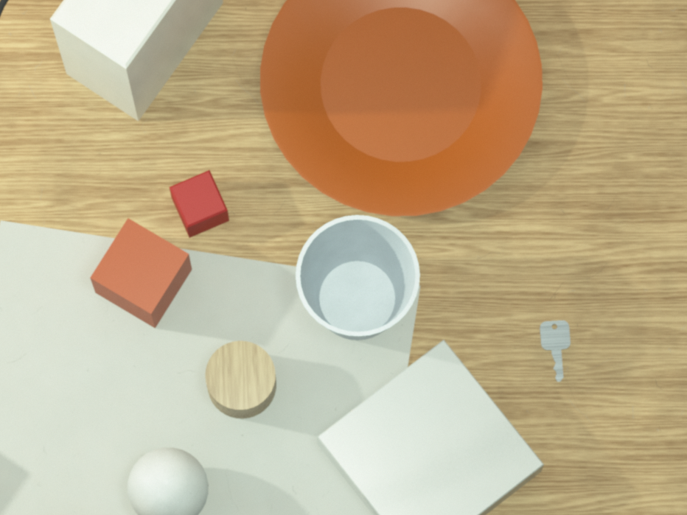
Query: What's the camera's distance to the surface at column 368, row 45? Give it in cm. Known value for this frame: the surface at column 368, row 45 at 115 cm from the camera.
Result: I'll go with the given 115 cm.
